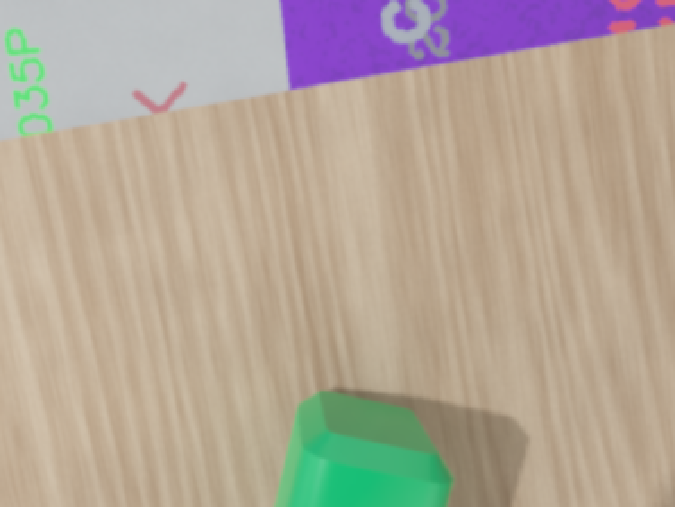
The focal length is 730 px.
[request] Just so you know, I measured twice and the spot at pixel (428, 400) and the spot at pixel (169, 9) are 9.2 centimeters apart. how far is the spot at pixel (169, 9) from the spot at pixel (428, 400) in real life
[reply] 9.2 centimeters
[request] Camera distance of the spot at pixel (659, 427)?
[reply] 15.3 centimeters
